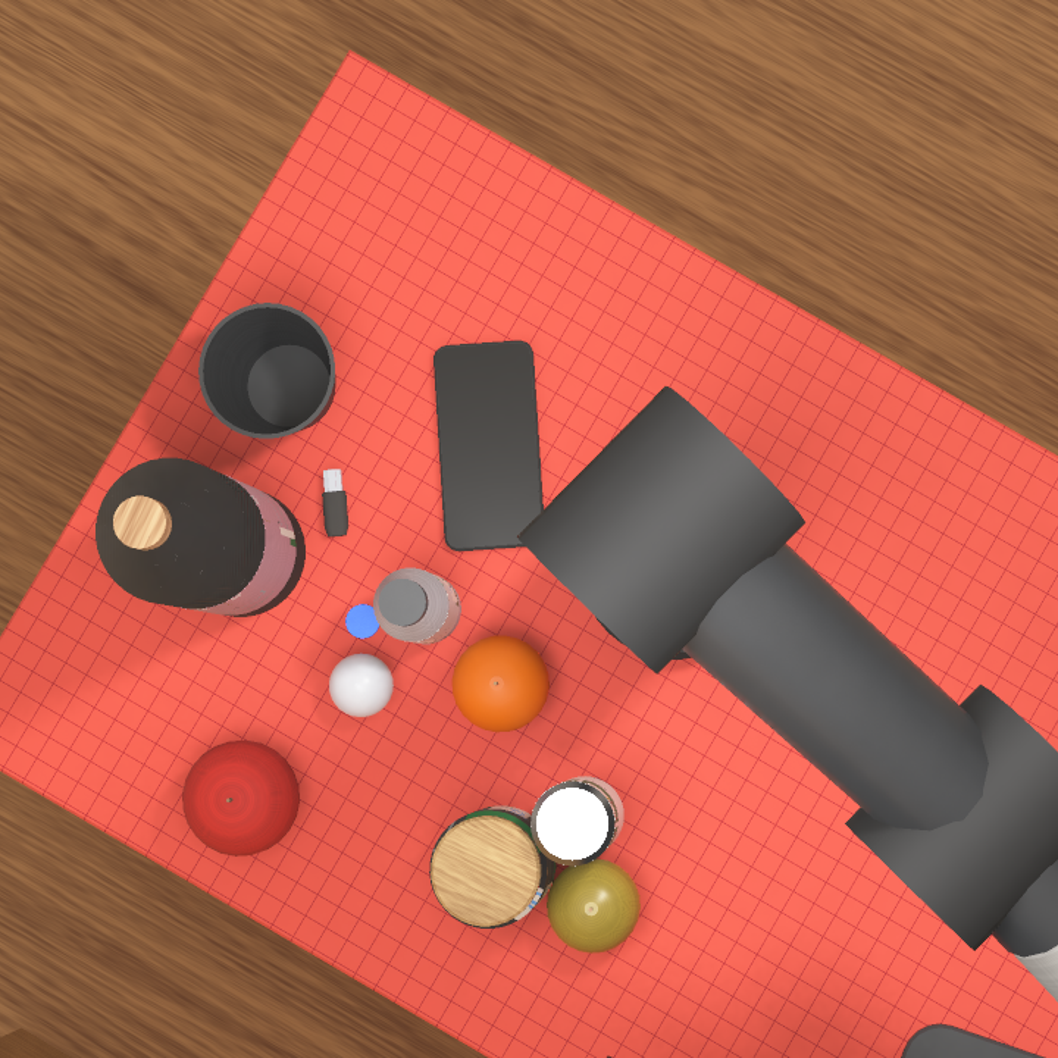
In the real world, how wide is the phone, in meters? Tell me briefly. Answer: I'd say 0.07m.
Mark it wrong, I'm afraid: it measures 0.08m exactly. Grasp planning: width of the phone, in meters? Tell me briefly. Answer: It's 0.08m.
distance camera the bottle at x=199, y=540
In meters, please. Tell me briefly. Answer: That's 1.91m.
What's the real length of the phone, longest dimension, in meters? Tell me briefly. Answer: It's 0.17m long.
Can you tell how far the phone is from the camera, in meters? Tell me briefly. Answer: Depth: 2.22m.
